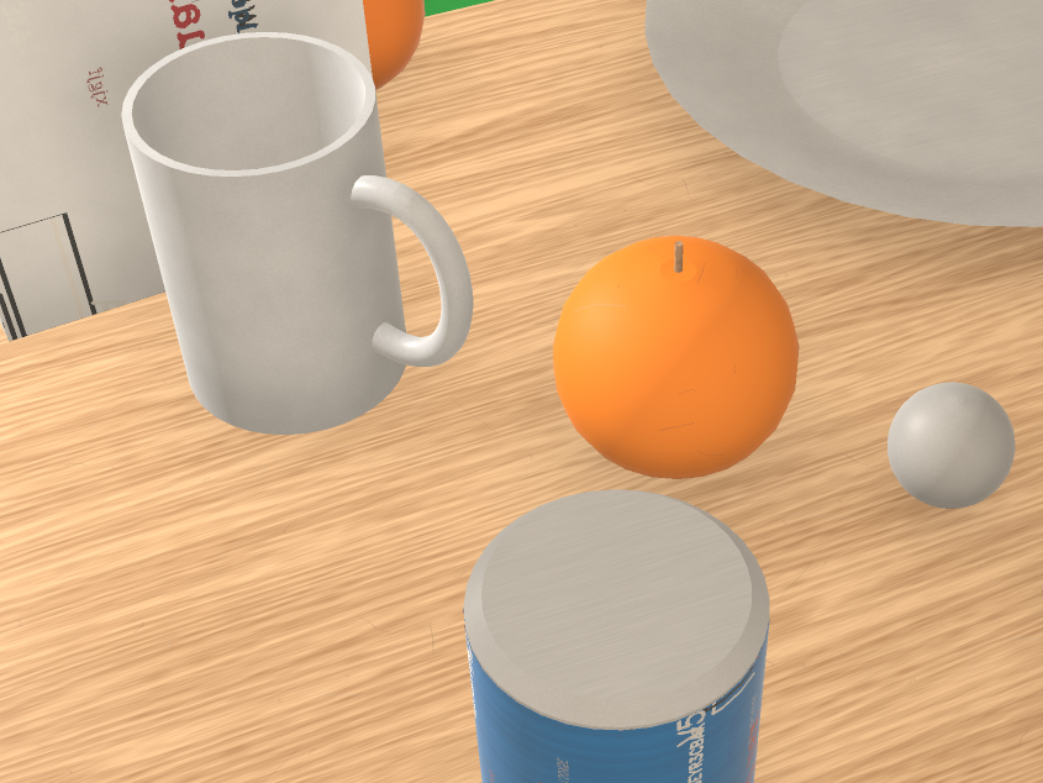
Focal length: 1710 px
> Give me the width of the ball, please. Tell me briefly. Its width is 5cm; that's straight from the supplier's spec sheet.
5cm
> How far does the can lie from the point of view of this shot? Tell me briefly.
Depth: 44.9cm.
